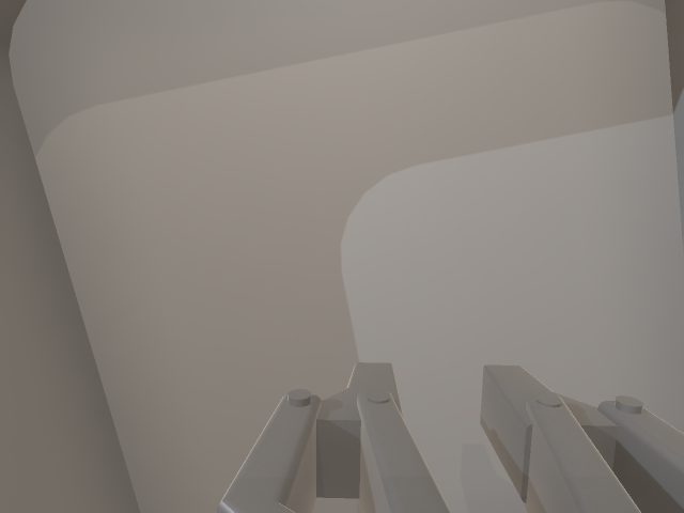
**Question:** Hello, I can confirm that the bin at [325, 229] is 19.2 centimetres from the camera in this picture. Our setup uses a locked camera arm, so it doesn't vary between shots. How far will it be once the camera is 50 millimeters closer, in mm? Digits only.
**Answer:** 142

